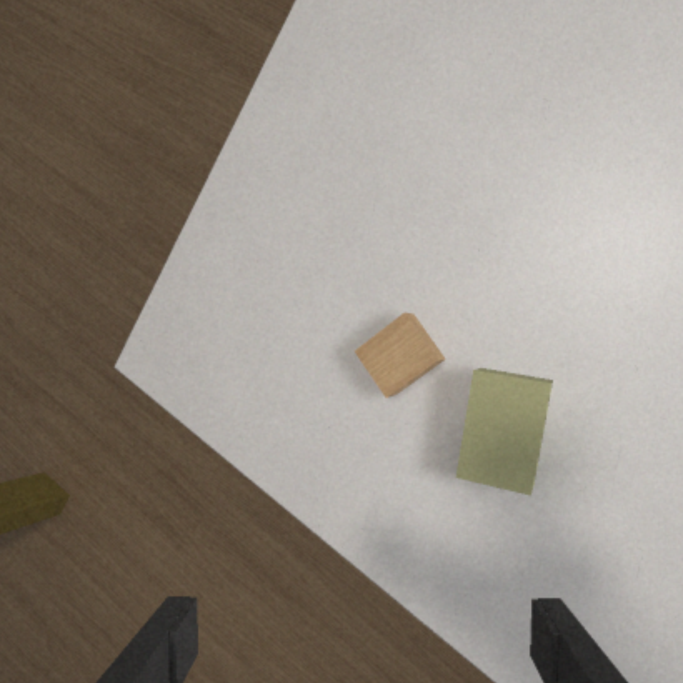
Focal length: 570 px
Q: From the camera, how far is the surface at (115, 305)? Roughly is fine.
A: 163 centimetres
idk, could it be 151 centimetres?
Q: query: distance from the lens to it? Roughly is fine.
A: 163 centimetres
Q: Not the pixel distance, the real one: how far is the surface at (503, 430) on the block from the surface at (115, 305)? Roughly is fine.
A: 149 centimetres
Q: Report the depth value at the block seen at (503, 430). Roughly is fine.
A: 34 centimetres
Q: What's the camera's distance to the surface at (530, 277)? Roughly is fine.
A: 37 centimetres
